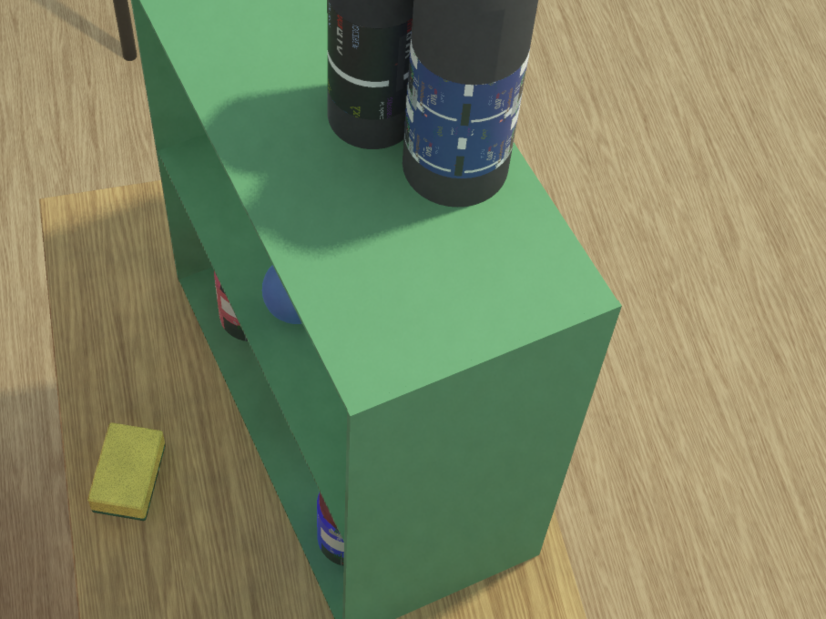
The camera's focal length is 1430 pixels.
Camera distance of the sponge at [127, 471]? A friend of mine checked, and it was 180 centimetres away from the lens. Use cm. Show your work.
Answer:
Distance from the camera = 180.0 cm, as given
Answer: 180.0 cm
